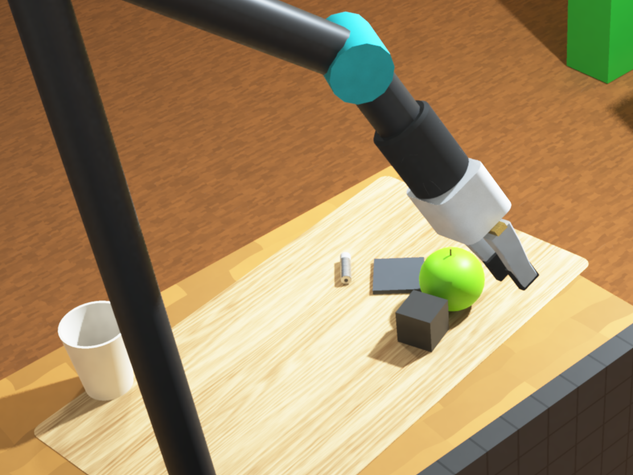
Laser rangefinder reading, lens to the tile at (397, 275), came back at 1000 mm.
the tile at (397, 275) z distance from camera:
1000 mm.
